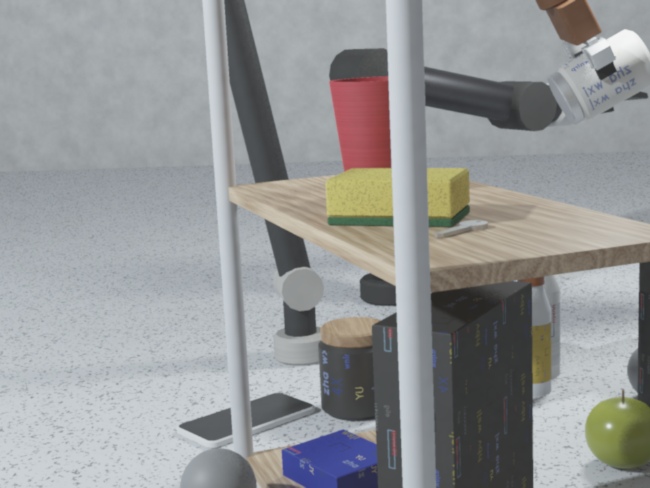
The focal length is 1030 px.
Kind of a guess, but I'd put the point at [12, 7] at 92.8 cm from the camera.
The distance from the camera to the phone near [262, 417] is 112.1 cm.
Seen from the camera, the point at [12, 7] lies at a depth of 341.2 cm.
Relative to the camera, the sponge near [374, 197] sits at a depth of 72.5 cm.
